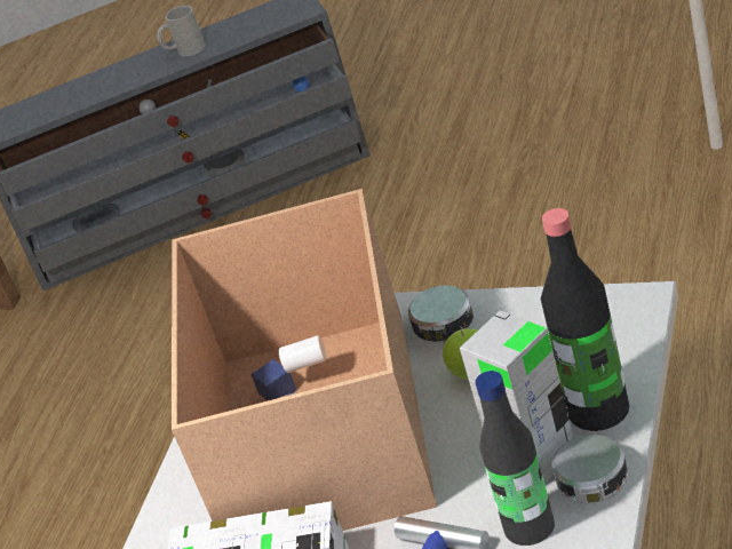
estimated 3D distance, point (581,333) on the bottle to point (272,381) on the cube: 0.5 m
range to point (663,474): 3 m
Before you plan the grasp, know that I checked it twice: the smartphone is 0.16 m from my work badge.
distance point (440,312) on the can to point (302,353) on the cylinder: 0.2 m
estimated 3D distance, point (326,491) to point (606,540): 0.3 m
